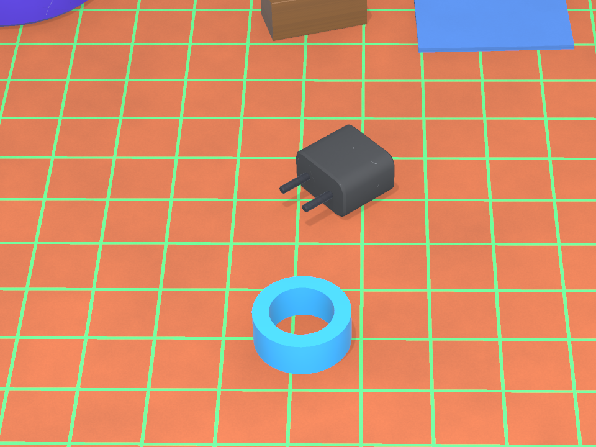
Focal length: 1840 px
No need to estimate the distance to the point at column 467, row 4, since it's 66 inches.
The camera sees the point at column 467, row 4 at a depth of 66 inches.
